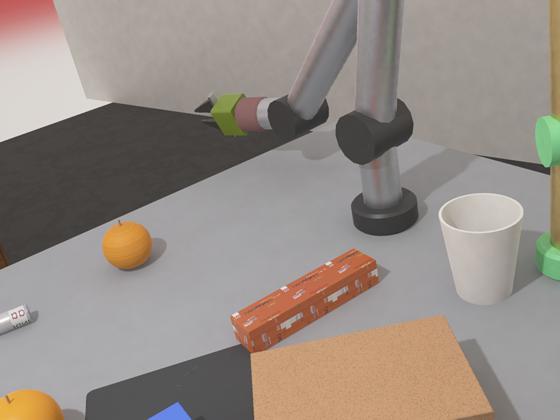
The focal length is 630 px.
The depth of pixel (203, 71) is 159.8 inches.
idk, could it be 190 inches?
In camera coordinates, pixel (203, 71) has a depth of 159.8 inches.
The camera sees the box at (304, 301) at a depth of 29.1 inches.
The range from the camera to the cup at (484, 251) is 26.8 inches.
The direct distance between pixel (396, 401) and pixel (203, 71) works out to 146.5 inches.
